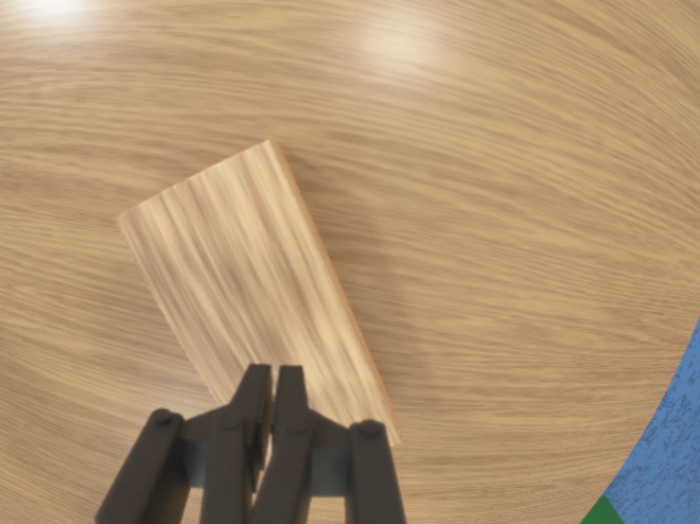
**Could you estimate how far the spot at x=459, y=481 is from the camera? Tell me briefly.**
0.188 m from the camera.

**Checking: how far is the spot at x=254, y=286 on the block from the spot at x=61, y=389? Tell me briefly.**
I get 0.137 m.

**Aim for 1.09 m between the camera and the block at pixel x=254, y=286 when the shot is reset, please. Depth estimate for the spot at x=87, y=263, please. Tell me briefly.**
I'd estimate 0.137 m.

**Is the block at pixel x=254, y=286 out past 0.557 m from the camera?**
No

